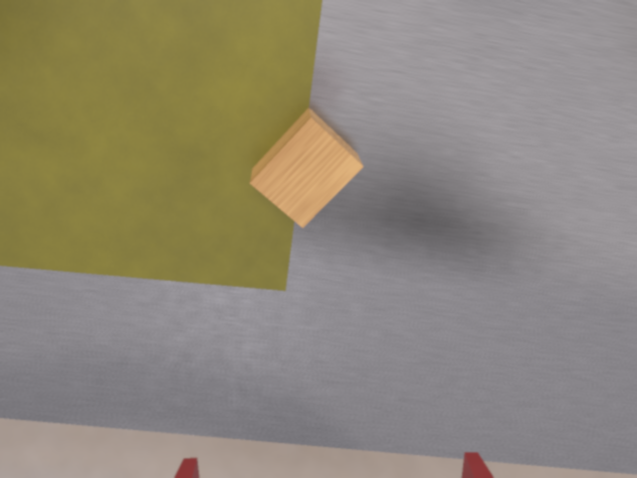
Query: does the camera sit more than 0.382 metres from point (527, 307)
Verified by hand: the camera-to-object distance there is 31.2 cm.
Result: No.
